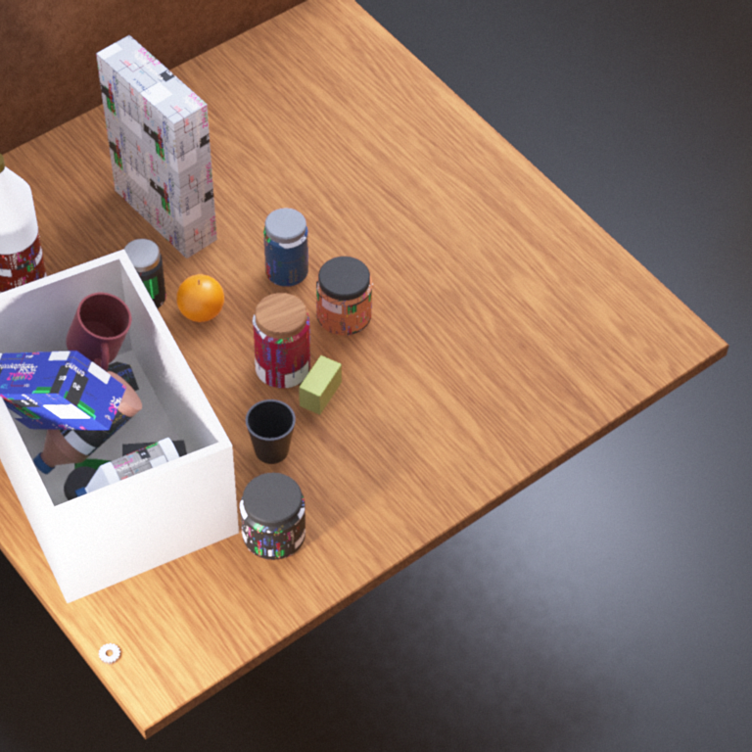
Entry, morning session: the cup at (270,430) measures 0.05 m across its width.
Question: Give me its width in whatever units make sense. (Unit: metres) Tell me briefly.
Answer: 0.05 m

